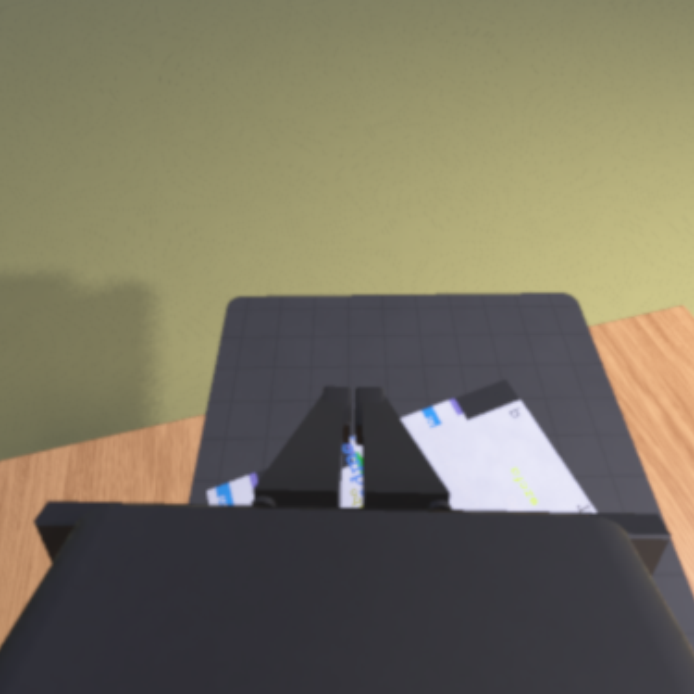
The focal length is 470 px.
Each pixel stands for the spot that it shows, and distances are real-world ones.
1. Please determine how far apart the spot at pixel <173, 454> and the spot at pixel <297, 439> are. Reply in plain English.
Straight-line distance, the spot at pixel <173, 454> to the spot at pixel <297, 439>: 35.5 centimetres.
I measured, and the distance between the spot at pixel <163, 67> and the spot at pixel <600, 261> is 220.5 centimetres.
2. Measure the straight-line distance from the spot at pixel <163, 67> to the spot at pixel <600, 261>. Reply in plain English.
Measured point to point, the spot at pixel <163, 67> and the spot at pixel <600, 261> are 220.5 centimetres apart.
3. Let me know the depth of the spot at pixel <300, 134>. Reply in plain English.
In camera coordinates, the spot at pixel <300, 134> has a depth of 192.2 centimetres.
